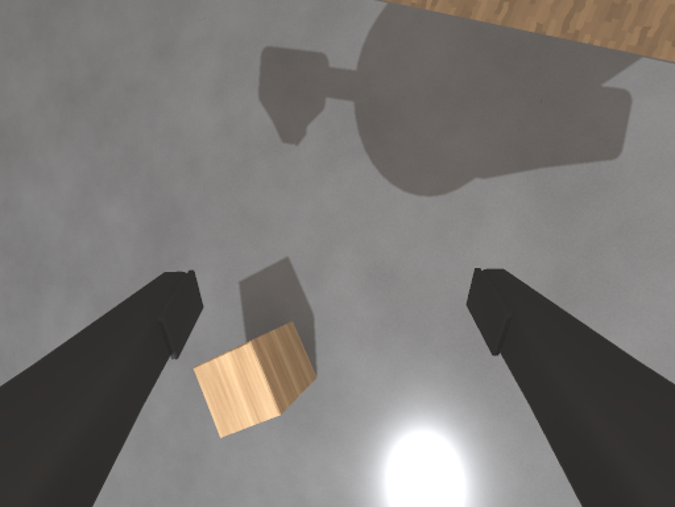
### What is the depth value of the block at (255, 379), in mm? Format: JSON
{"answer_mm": 143}

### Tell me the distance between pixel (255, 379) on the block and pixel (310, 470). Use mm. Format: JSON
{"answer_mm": 78}

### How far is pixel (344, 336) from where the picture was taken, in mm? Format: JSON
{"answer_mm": 178}

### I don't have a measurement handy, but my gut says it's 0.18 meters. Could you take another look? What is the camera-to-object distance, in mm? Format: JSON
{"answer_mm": 178}

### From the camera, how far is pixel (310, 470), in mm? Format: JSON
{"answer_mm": 184}

